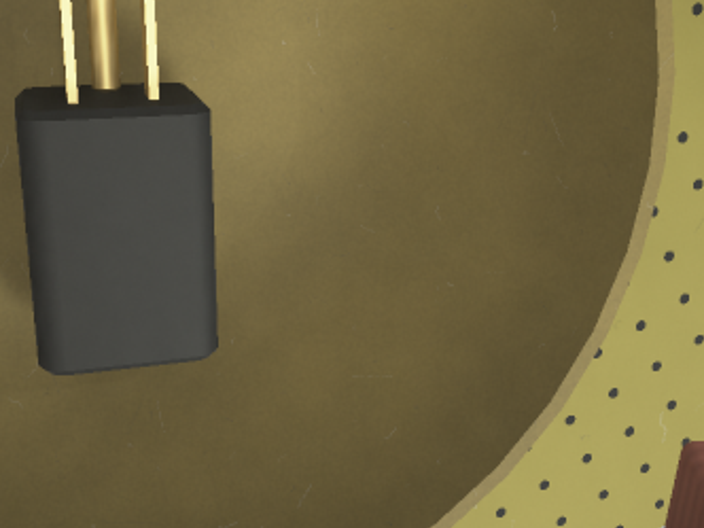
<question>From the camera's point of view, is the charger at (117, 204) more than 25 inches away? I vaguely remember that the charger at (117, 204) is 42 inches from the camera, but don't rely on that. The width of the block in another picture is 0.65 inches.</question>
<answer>no</answer>
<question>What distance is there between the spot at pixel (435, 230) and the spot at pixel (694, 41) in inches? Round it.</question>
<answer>A straight line from the spot at pixel (435, 230) to the spot at pixel (694, 41) would be 3 inches long.</answer>
